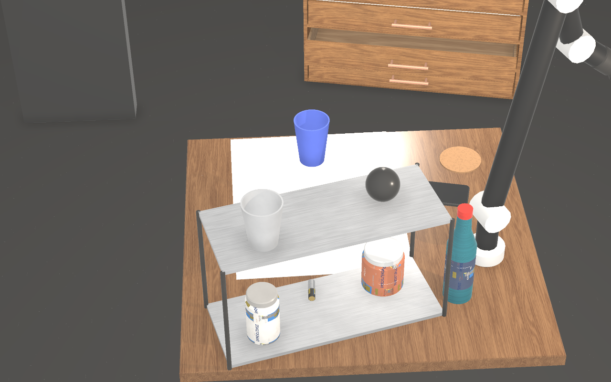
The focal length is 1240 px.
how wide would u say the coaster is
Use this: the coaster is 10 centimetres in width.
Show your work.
Actual span ≈ 10.0 cm (from the question)
There's nothing to calculate: the width is 10.0 cm.
